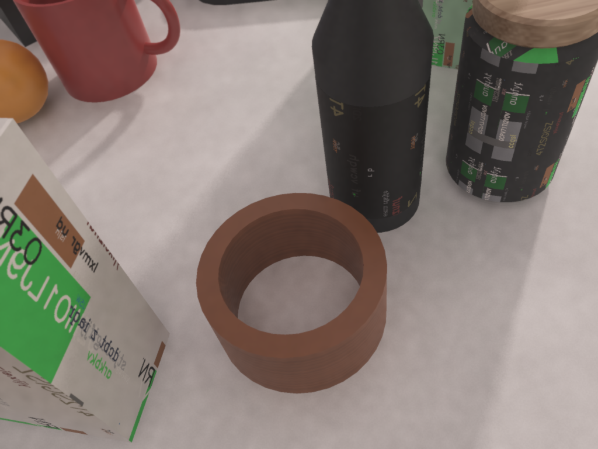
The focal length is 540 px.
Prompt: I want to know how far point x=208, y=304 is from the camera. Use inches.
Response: 11

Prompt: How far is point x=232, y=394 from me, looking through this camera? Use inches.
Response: 11

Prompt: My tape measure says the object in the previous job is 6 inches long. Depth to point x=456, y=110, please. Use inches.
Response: 12

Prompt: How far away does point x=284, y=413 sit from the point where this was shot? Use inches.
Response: 11

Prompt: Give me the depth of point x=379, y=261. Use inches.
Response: 11

